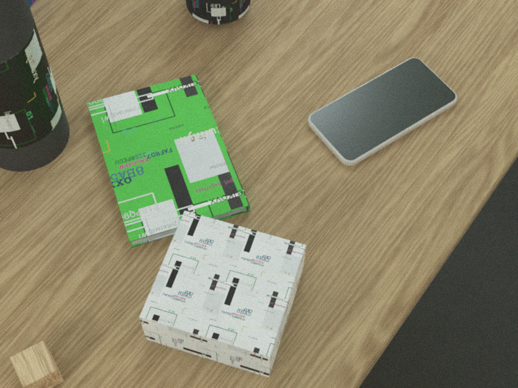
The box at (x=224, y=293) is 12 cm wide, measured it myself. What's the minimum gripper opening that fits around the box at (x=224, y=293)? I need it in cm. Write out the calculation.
True size = 12.0 cm (from the question)
There's nothing to calculate: the width is 12.0 cm.
